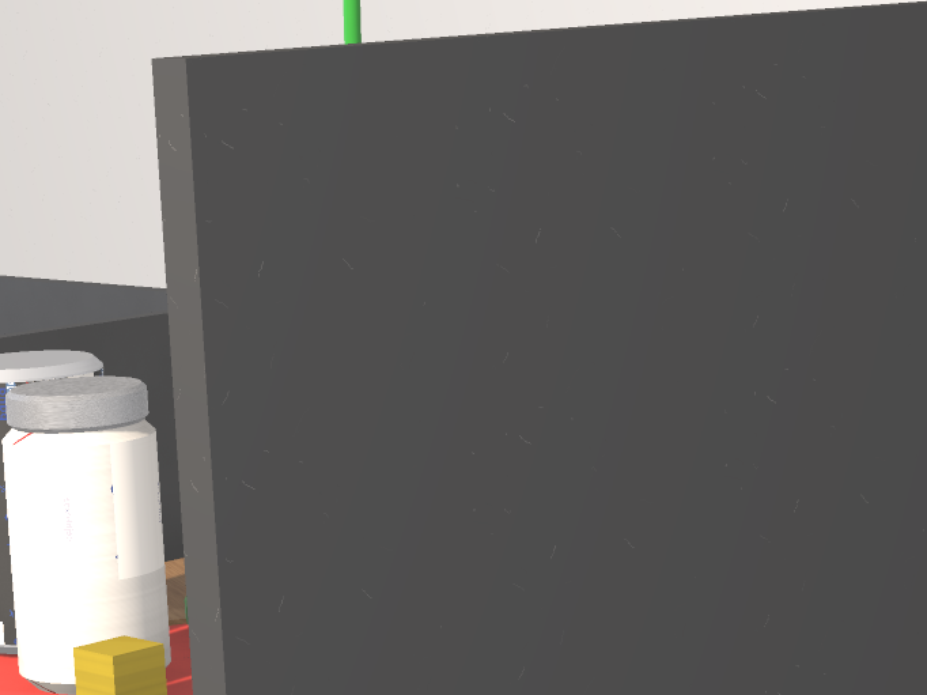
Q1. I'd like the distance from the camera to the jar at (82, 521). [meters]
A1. I'd say 1.204 meters.

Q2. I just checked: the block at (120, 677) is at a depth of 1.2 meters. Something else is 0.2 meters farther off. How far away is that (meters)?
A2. It works out to 1.4 meters.

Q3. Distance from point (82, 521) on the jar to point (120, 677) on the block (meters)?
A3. Straight line: 0.069 meters.

